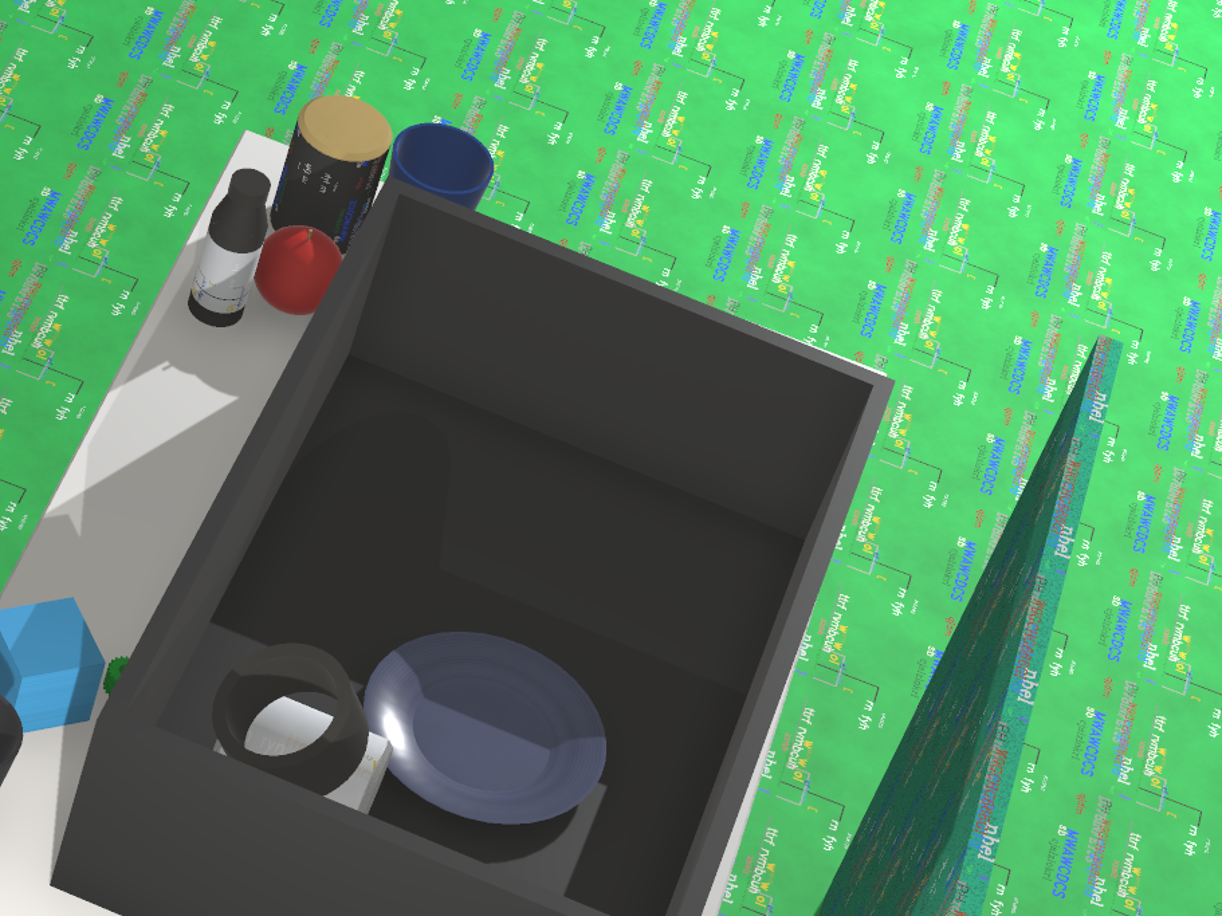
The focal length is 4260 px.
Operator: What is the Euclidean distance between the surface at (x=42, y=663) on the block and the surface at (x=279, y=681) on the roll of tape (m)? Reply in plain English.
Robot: The 3D distance between the surface at (x=42, y=663) on the block and the surface at (x=279, y=681) on the roll of tape comes to 0.16 m.
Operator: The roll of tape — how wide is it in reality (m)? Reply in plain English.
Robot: The physical width of the roll of tape comes out to 0.1 m.
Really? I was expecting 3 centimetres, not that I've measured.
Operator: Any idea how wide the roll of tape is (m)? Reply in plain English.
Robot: The width of the roll of tape is 0.1 m.
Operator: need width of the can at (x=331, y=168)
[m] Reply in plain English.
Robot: The physical width of the can at (x=331, y=168) comes out to 0.07 m.
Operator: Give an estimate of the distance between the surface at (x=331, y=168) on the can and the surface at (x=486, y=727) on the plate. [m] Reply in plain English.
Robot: Measured in 3D, the distance from the surface at (x=331, y=168) on the can to the surface at (x=486, y=727) on the plate is 0.49 m.
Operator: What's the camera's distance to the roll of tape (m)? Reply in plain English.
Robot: The roll of tape is at a depth of 2.84 m.
